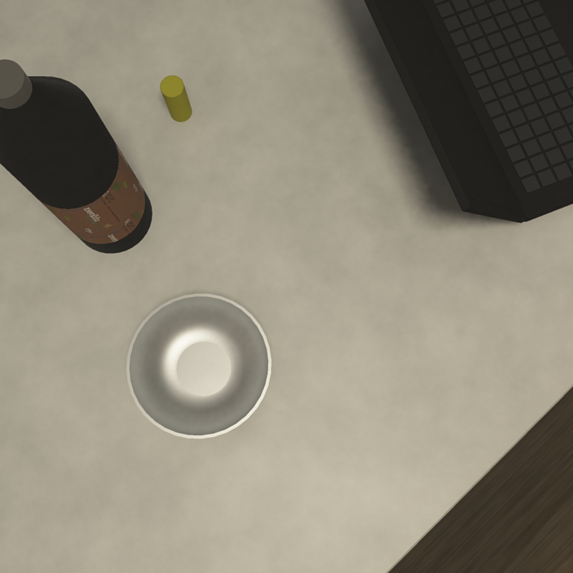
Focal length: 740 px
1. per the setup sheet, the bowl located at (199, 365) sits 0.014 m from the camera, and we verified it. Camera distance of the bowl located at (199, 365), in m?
It looks closer to 0.782 m, so I'd double-check that 0.014 m.
